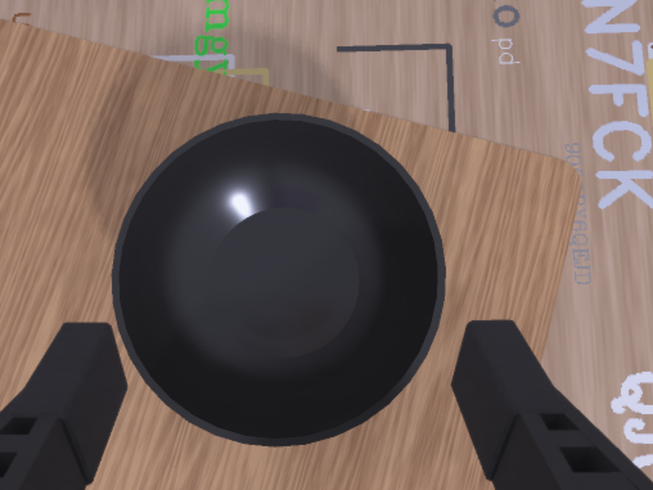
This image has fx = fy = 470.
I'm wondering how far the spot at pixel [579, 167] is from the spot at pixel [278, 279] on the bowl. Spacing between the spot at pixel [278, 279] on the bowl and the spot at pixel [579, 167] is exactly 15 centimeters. 15 centimeters
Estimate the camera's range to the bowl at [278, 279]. 21.6 centimeters
